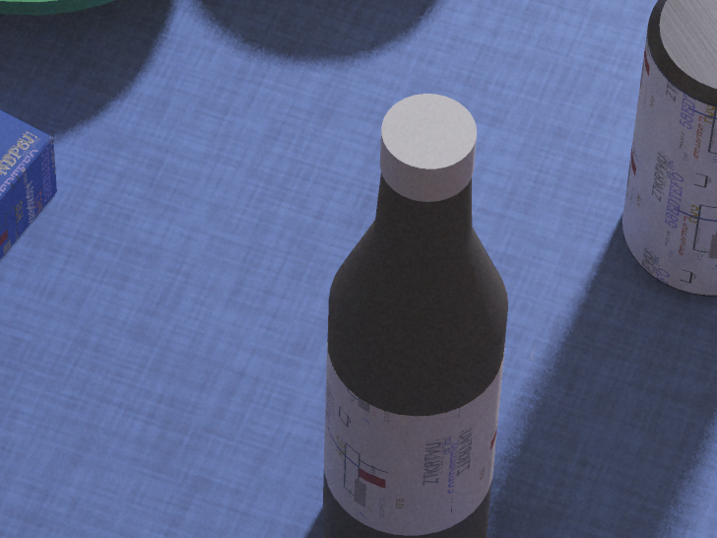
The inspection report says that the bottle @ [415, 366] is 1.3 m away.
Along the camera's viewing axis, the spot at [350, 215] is 1.52 m out.
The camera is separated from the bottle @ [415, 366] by 1.3 m.
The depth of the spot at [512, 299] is 1.5 m.
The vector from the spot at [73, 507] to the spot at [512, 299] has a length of 0.19 m.
